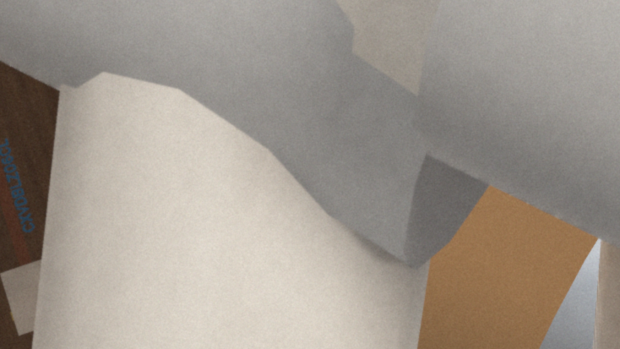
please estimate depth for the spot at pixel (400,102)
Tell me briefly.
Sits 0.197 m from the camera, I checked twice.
0.197 m, going by the figure you gave.
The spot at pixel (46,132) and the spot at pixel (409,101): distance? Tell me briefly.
I get 1.027 m.
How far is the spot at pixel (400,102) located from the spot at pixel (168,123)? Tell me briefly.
It comes to 0.027 m.
